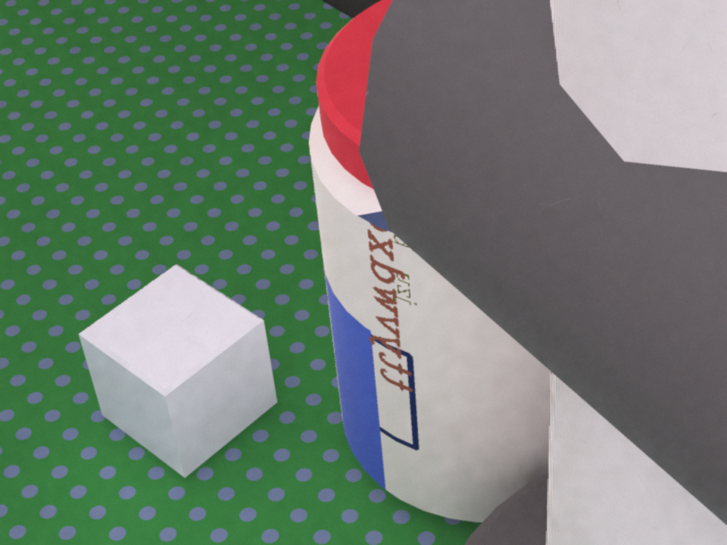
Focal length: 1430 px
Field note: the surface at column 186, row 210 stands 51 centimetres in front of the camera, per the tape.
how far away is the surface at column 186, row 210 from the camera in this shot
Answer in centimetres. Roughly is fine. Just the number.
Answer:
51
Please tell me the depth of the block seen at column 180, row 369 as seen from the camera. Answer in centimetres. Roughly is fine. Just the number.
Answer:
40
